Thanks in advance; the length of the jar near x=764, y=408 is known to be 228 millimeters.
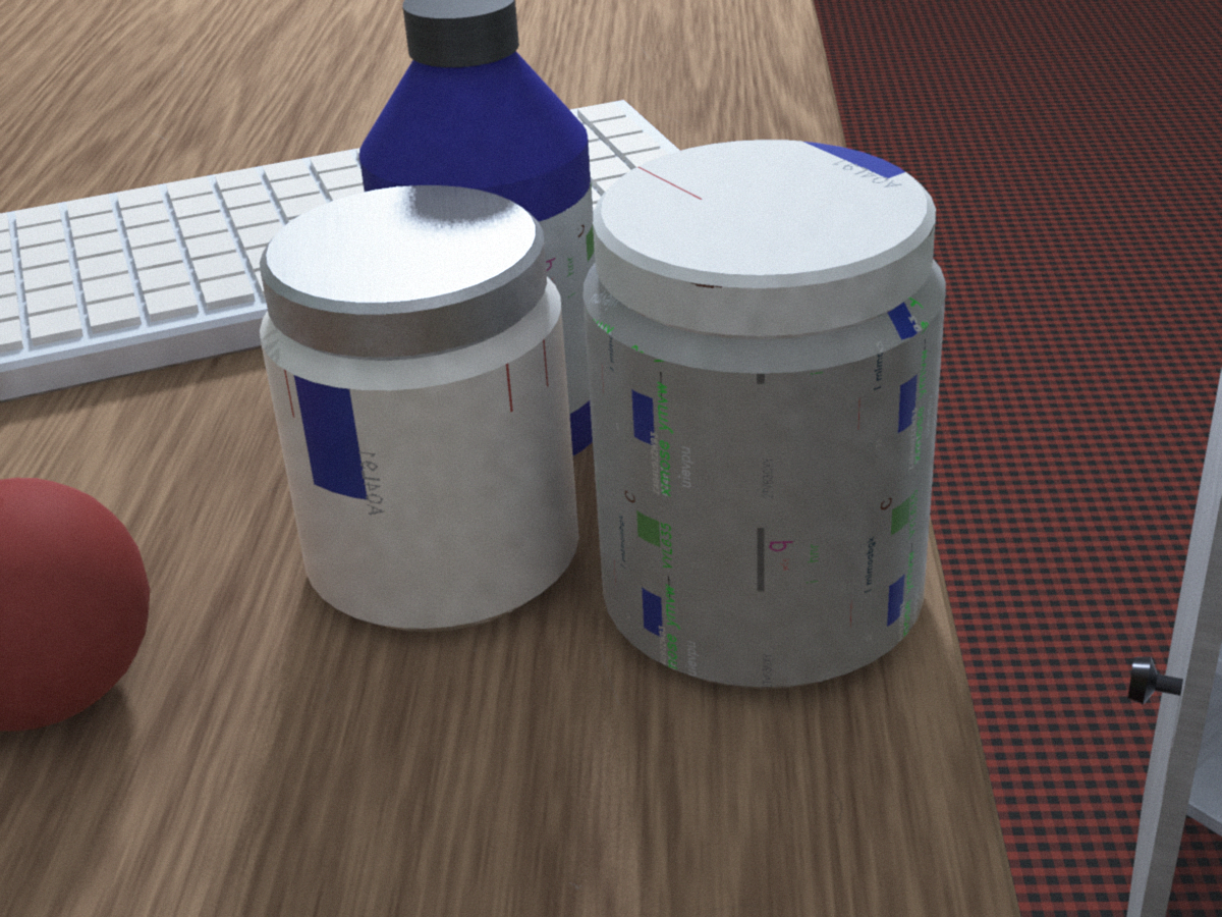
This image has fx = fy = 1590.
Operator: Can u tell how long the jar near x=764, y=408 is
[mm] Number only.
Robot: 228
